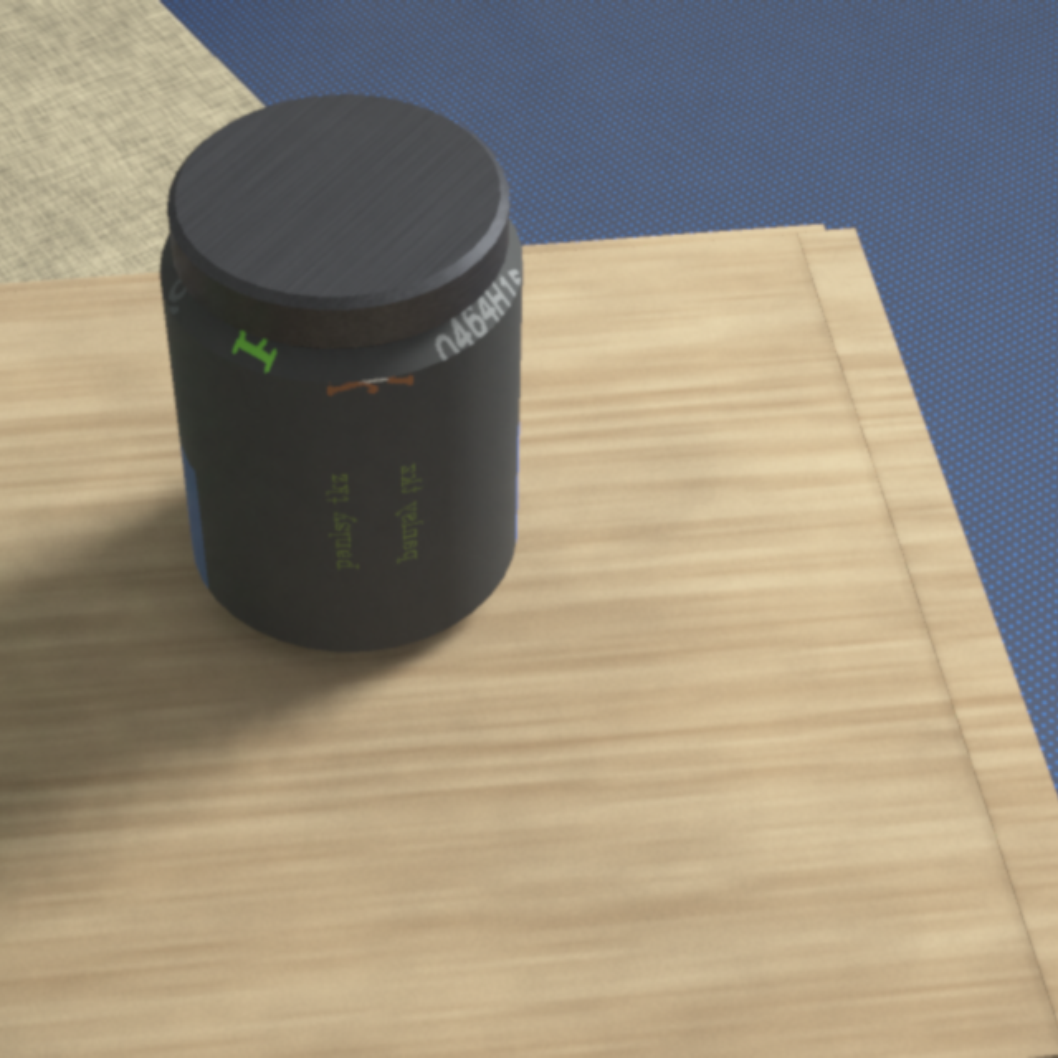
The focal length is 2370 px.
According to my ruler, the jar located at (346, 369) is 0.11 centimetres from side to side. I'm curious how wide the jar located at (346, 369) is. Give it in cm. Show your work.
0.11 centimetres can't be right, so I'll go by the picture.
Distance ≈ 54.6 cm
Opposite edges: (172, 372), (519, 372)
Apparent span = 519 - 172 = 347 px
True span = distance * apparent span / focal length = 54.6 * 347 / 2370 = 8.0 cm
